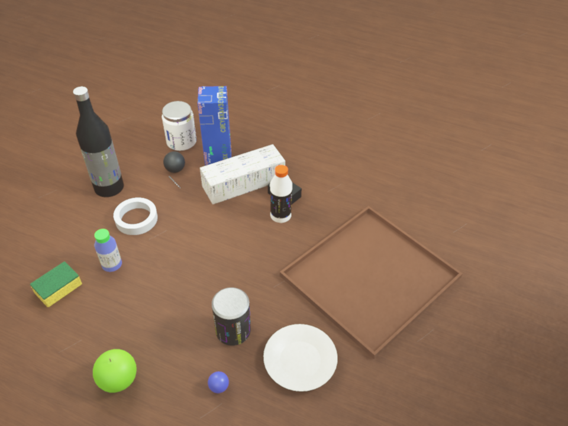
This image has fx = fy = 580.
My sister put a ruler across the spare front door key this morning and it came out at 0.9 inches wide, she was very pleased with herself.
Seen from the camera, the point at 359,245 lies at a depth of 54.1 inches.
